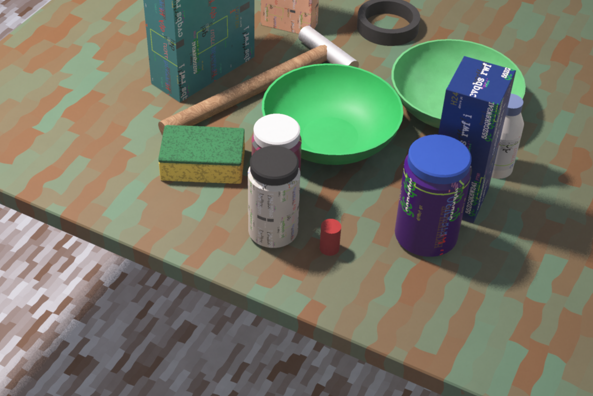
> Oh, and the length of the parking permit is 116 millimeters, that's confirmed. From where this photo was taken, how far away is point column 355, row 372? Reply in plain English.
It's about 1913 millimeters away.
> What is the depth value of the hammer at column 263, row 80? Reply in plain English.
1436 millimeters.
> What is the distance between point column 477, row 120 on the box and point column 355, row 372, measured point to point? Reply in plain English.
Around 866 millimeters, point to point.
